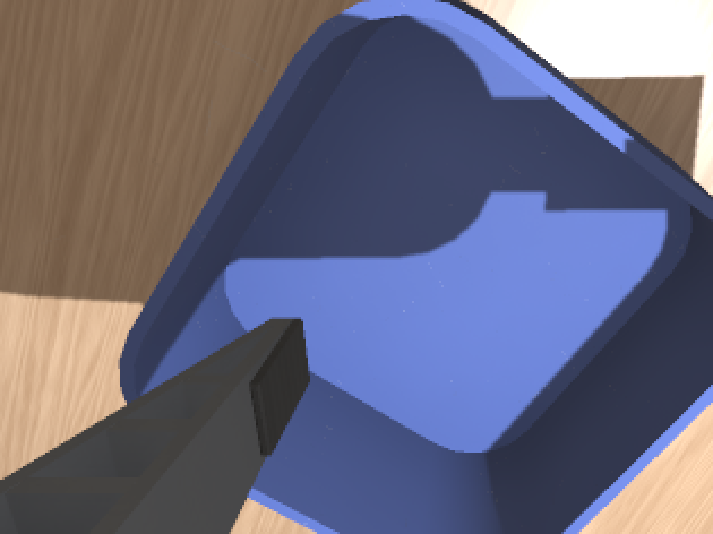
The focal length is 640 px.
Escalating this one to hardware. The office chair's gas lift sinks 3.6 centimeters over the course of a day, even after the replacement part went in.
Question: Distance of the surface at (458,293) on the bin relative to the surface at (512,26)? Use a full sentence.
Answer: Measured point to point, the surface at (458,293) on the bin and the surface at (512,26) are 9.2 centimeters apart.

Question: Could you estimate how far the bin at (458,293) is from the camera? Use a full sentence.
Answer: The distance from the camera to the bin at (458,293) is 22.6 centimeters.

